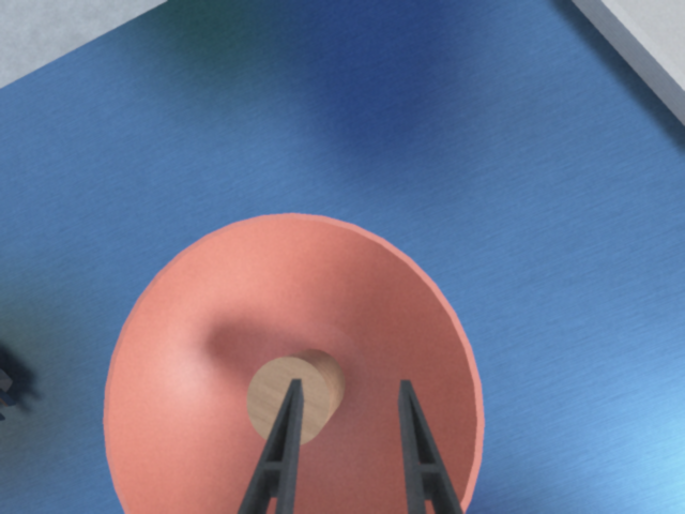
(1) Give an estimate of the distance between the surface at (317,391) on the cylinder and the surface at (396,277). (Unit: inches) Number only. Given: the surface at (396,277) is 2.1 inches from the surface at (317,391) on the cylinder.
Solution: 2.1
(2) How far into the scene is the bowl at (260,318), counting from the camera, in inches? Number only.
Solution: 7.4
